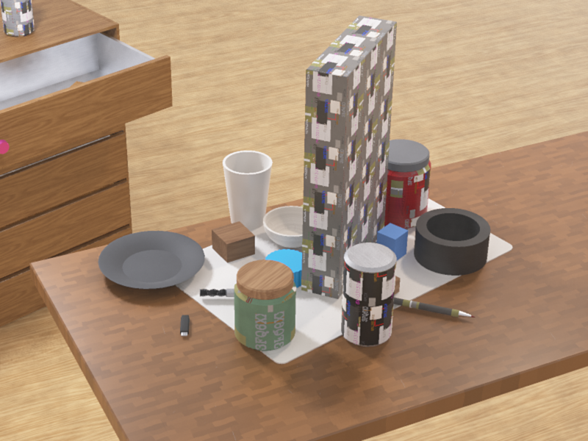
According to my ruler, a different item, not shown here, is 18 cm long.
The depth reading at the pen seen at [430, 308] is 163 cm.
